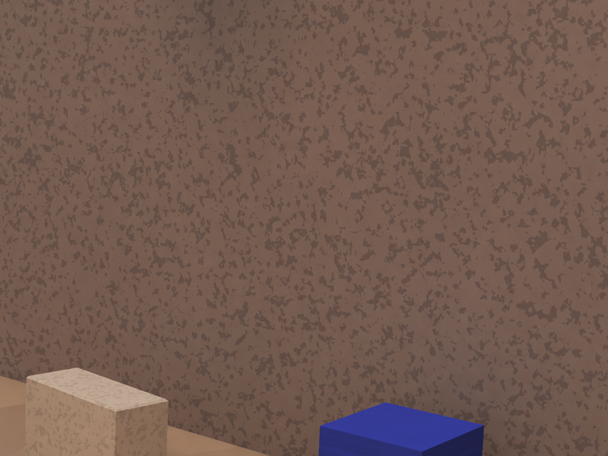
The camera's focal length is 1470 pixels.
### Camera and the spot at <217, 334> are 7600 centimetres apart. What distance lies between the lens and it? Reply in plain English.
I think there's been a mix-up: it looks like 64 centimetres, not 7600 centimetres.

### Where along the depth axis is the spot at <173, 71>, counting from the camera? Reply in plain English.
Somewhere near 64 centimetres.

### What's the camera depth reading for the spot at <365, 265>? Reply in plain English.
The camera is 59 centimetres from the spot at <365, 265>.

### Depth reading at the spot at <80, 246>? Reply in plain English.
Around 69 centimetres.

